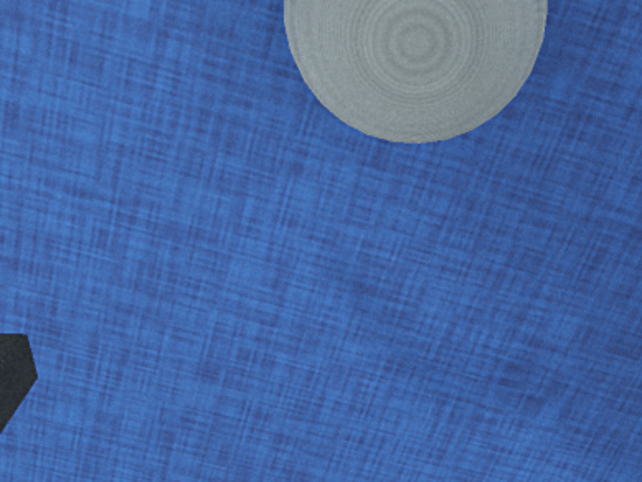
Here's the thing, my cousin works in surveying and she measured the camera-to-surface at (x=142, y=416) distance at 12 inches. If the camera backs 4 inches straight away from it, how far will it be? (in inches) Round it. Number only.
16
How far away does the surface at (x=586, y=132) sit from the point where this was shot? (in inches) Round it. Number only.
9
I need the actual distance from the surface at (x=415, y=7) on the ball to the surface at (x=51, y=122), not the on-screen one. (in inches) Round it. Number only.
6
